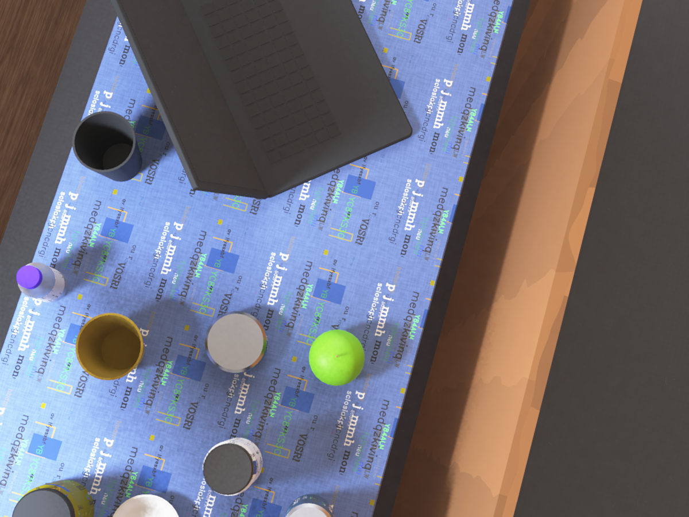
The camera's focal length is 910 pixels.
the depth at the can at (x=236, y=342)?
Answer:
approximately 125.4 cm
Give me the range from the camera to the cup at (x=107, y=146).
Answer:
approximately 131.8 cm
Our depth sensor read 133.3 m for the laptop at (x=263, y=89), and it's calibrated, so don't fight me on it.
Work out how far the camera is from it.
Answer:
It looks closer to 133.3 cm, so I'd double-check that 133.3 m.
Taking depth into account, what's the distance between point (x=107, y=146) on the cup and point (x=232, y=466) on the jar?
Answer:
approximately 50.1 cm
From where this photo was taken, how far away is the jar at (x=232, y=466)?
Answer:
approximately 113.8 cm
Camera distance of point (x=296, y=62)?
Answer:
approximately 134 cm
